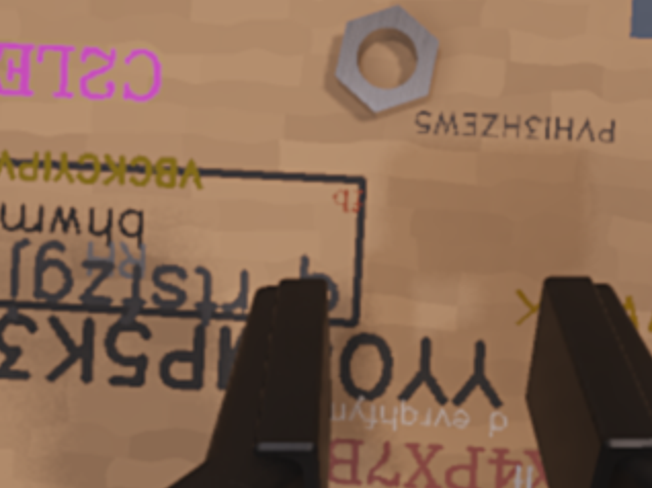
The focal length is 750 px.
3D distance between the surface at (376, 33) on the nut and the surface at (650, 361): 14.3 centimetres
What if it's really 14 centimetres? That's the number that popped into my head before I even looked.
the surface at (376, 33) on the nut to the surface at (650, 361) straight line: 14.3 centimetres
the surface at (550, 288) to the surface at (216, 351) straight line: 14.2 centimetres
